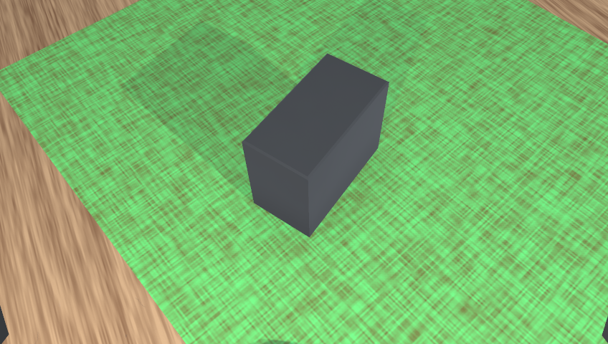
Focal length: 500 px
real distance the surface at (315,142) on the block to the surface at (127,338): 17 cm
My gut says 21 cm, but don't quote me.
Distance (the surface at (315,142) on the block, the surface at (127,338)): 17 cm
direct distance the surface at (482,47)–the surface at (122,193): 34 cm
